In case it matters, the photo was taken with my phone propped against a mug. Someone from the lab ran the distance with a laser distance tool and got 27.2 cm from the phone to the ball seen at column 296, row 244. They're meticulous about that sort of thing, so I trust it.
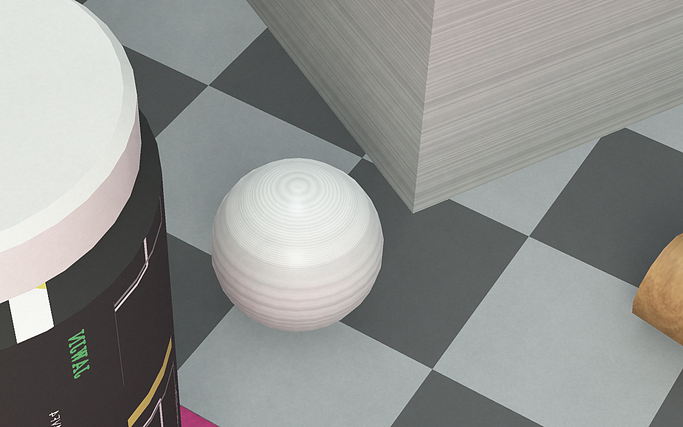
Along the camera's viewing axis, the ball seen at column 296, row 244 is 27.2 cm out.
